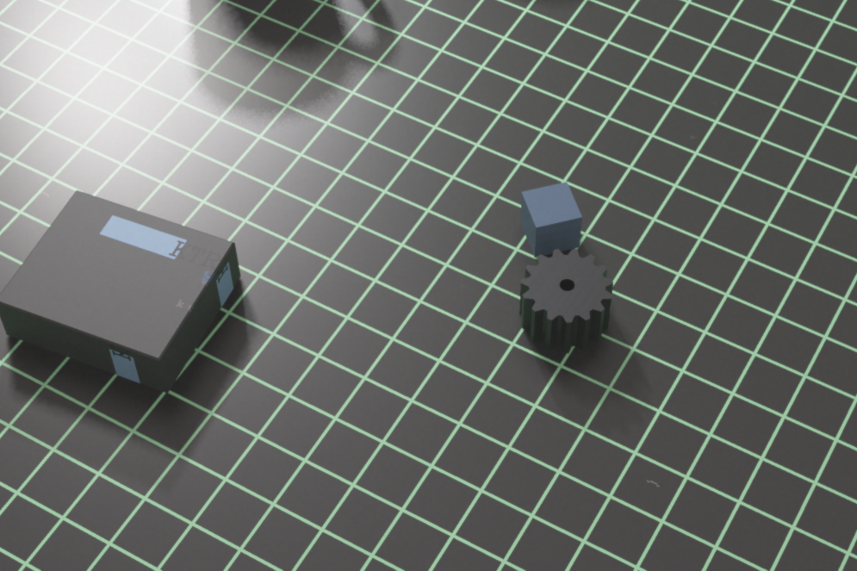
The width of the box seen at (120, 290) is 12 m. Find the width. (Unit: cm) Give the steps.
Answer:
12 m can't be right, so I'll go by the picture.
Distance from the camera ≈ 73.3 cm
Edges: (28, 255), (211, 321)
Size in the image = √((211 - 28)² + (321 - 255)²) = 195 px
Focal length ≈ 1640 px
Actual size = distance from the camera · size in the image / focal length = 73.3 · 195 / 1640 = 8.7 cm
